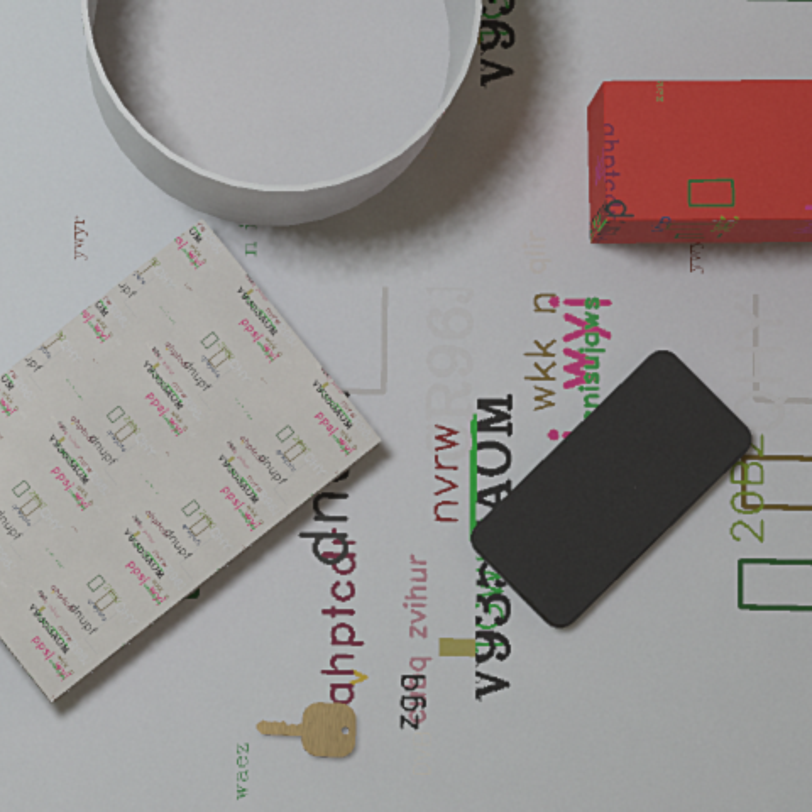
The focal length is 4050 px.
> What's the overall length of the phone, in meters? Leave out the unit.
0.14
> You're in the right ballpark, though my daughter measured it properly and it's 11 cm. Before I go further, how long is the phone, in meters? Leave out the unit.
0.11
